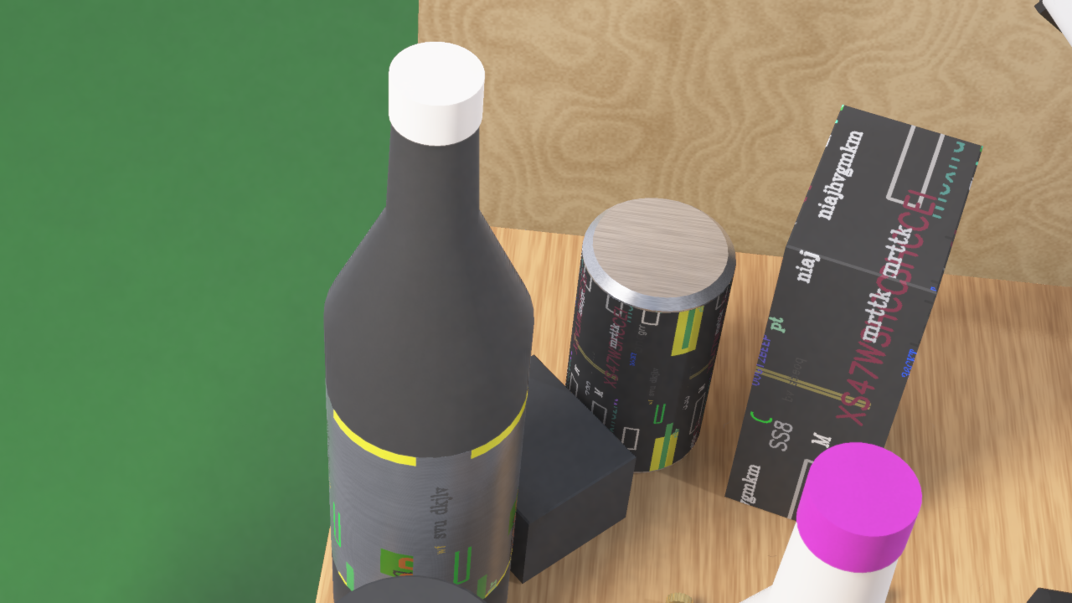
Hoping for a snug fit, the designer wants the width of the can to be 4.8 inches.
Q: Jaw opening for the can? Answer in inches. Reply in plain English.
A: It measures about 2.5 inches.
